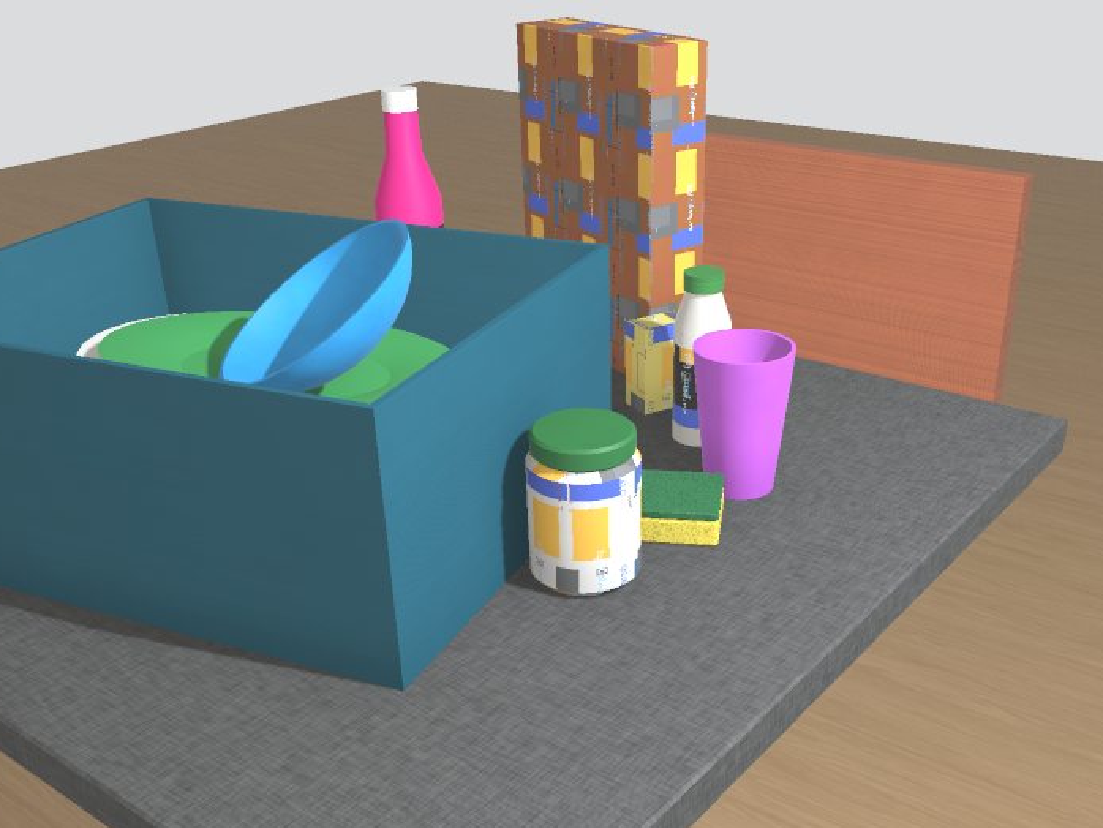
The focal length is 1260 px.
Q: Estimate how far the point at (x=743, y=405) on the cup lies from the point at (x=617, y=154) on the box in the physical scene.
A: 28.9 centimetres.
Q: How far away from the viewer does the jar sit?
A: 74.1 centimetres.
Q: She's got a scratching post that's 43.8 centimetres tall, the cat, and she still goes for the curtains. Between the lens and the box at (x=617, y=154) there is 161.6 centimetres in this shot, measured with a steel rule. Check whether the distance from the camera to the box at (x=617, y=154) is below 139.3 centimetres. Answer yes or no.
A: No.
